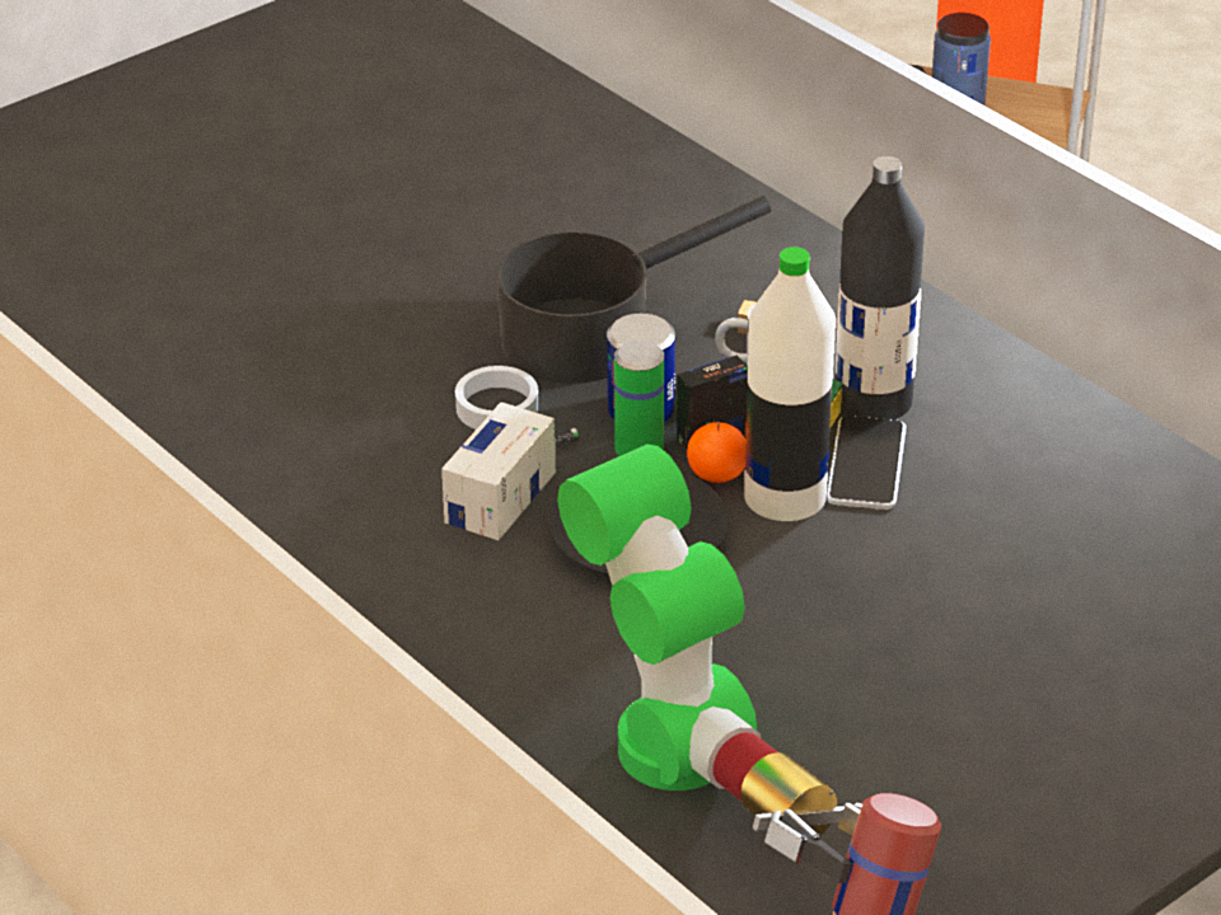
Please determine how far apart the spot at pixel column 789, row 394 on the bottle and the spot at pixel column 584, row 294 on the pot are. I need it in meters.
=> 0.49
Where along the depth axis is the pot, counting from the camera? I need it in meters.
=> 3.45
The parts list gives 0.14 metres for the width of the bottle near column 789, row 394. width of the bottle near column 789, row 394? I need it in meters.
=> 0.14
